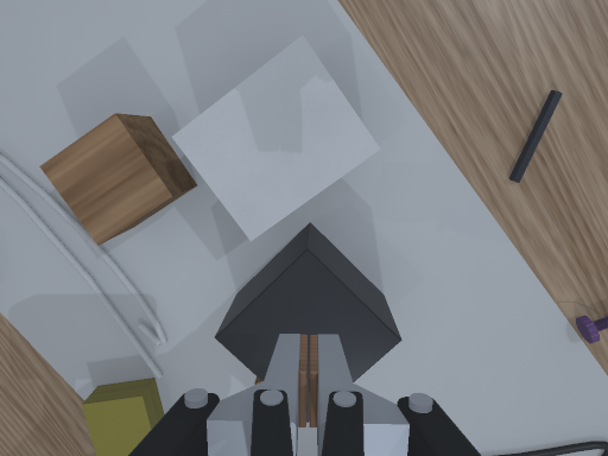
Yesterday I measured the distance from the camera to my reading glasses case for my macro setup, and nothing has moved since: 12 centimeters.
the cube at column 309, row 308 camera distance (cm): 19.2
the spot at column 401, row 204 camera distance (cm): 23.9
